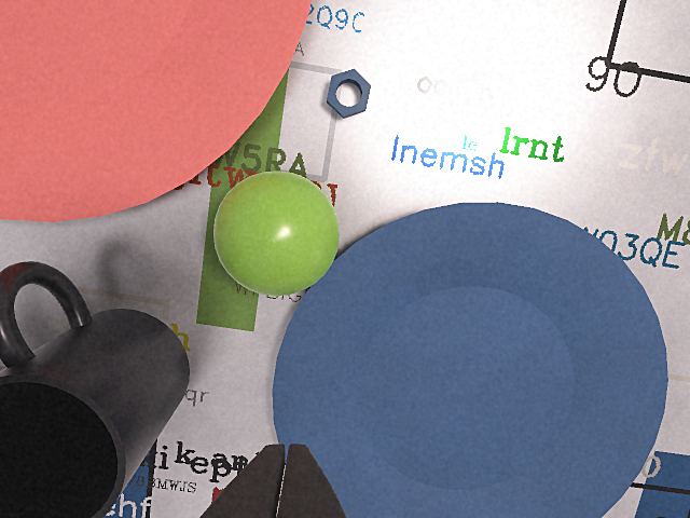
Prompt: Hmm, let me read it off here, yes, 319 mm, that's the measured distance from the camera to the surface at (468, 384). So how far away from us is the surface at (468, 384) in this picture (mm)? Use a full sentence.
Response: Measured from the camera, the surface at (468, 384) is 319 mm away.

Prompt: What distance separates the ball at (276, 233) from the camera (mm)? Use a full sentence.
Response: The camera depth at the ball at (276, 233) is 233 mm.

